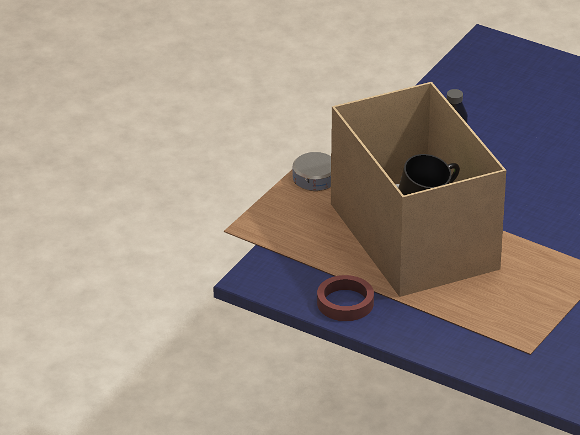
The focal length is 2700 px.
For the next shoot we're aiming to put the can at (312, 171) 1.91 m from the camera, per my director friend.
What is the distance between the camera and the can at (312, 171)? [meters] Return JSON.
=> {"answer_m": 5.03}
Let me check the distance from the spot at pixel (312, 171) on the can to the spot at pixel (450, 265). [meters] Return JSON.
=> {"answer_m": 0.38}
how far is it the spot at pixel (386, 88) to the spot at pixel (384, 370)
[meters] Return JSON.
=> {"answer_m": 1.09}
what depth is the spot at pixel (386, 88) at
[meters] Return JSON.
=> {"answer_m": 6.74}
